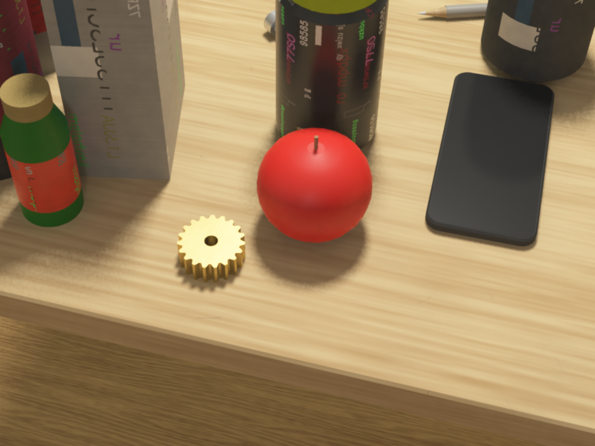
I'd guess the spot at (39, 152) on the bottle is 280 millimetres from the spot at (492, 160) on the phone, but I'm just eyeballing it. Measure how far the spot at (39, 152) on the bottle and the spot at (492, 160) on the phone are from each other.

Approx. 308 millimetres.

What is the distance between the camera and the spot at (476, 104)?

Approx. 791 millimetres.

